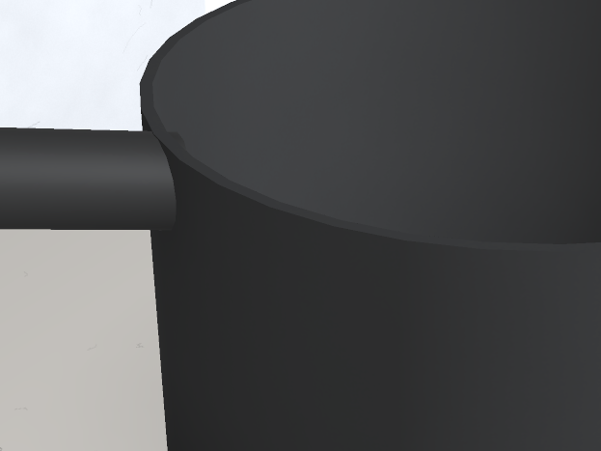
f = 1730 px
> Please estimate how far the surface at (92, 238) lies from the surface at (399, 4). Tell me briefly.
Approximately 5 in.
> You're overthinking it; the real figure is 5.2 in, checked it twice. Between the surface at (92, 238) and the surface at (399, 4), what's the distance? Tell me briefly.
5.2 in
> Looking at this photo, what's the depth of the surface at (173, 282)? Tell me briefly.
That's 15.6 in.
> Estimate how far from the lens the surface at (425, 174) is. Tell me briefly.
Depth: 20.2 in.
